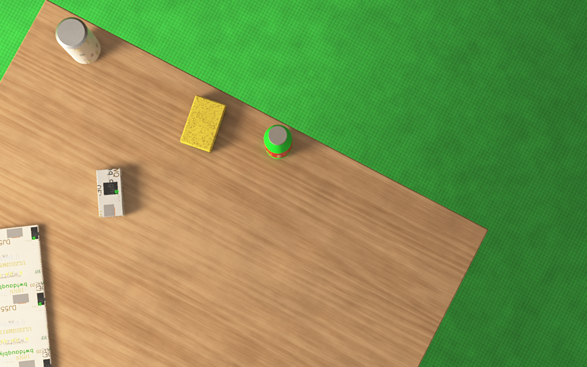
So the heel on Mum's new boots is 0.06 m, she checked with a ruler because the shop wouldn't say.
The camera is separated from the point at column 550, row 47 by 2.69 m.
